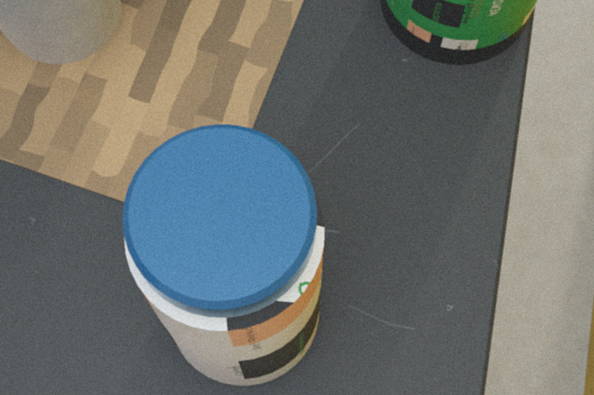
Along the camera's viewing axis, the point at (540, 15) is 116cm out.
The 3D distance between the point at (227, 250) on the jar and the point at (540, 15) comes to 95cm.
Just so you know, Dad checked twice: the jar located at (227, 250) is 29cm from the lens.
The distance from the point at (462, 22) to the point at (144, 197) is 18cm.
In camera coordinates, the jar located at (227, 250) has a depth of 29cm.
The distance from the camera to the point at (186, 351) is 37cm.
